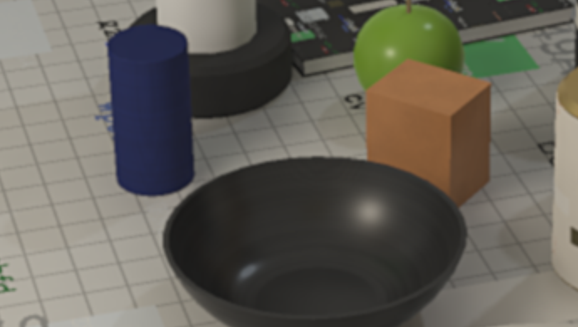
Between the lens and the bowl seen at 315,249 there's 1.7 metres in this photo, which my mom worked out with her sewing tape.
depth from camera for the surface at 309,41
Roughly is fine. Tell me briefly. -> Depth: 2 metres.
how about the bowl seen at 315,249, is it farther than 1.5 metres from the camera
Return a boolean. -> True
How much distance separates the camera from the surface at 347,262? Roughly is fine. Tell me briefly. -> It's 1.7 metres away.
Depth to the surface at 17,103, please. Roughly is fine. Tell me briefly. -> It's 1.9 metres away.
